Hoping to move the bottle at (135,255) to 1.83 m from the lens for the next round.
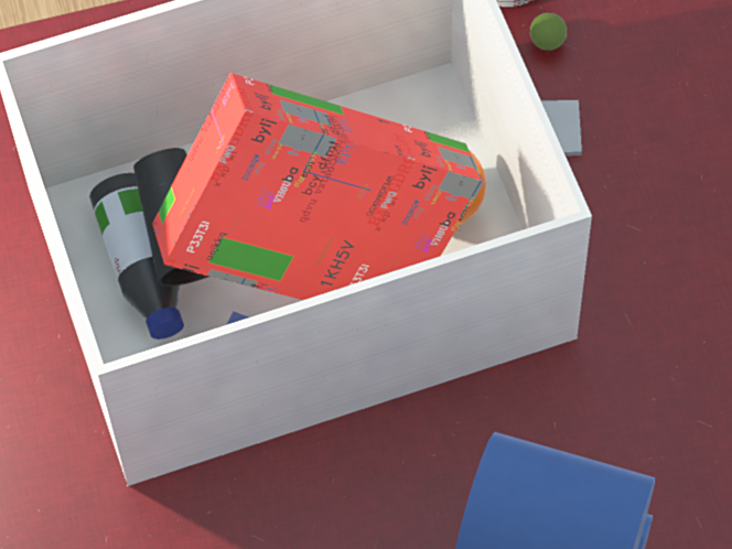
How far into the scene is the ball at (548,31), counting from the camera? 2.29 m
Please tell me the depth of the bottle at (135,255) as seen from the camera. 2.17 m
